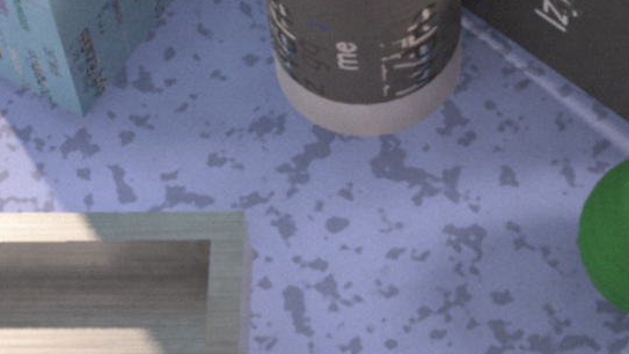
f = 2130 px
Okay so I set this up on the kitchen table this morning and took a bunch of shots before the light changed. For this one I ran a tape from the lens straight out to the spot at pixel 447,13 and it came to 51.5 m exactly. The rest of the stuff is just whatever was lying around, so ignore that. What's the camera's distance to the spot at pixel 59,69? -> about 53.4 cm
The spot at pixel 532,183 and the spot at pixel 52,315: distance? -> about 12.3 cm
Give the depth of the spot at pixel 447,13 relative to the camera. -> About 51.5 cm, going by the photo. Is 51.5 m a typo?
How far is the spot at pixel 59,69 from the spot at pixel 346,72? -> about 7.4 cm
